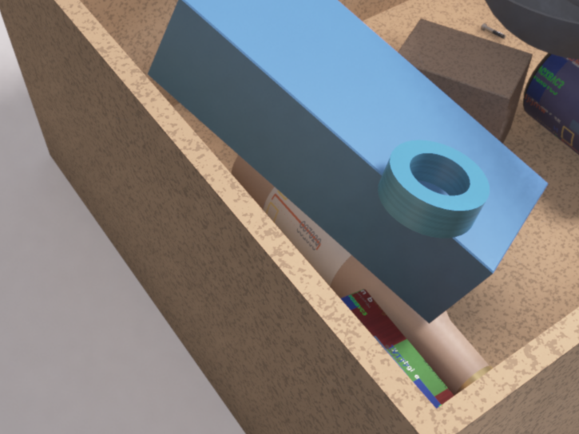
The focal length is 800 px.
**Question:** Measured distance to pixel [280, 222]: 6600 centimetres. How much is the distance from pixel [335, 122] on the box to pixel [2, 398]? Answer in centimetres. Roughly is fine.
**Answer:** 27 centimetres.

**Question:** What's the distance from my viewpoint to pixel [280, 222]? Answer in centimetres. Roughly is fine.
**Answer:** I think there's been a mix-up: it looks like 52 centimetres, not 6600 centimetres.

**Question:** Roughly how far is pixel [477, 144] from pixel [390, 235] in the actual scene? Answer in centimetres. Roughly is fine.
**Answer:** 8 centimetres.

